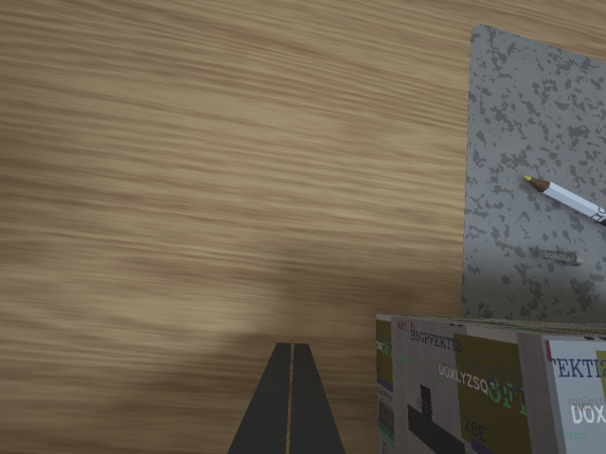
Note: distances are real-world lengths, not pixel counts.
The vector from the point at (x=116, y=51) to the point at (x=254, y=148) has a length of 0.087 meters.
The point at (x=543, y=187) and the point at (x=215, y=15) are 0.209 meters apart.
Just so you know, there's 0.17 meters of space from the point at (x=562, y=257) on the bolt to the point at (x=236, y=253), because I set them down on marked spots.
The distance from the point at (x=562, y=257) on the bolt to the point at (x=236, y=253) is 0.17 meters.
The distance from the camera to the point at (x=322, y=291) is 0.134 meters.
